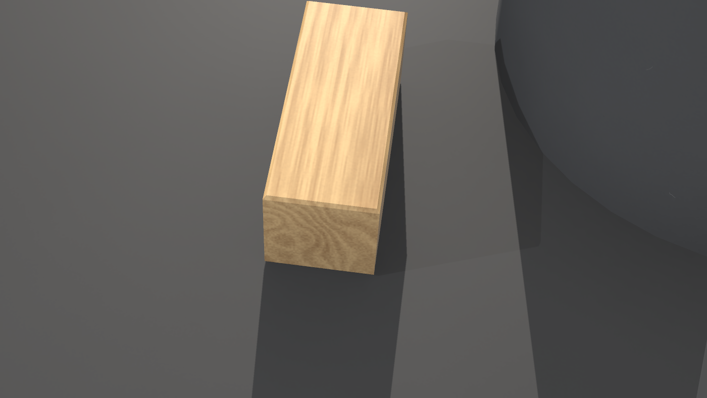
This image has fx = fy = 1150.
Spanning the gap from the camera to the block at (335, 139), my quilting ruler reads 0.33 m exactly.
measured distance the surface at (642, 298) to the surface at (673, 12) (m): 0.09
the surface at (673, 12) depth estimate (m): 0.29
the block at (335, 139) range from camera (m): 0.33
